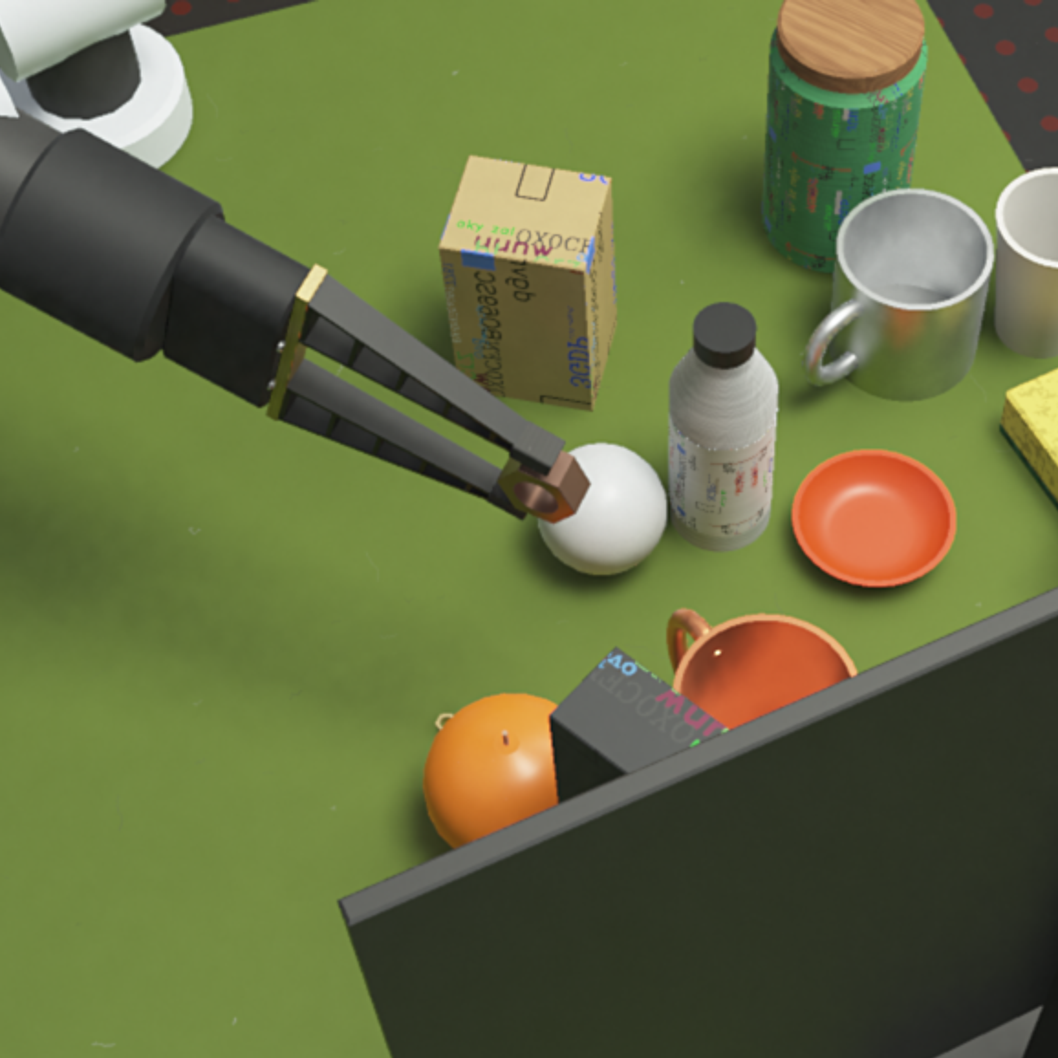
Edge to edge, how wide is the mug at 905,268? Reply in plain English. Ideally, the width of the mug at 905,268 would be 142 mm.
The mug at 905,268: about 80 mm.
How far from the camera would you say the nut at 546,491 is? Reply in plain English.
It's 928 mm away.
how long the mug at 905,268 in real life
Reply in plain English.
Roughly 112 mm.
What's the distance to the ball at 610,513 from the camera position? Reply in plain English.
Estimated at 1071 mm.
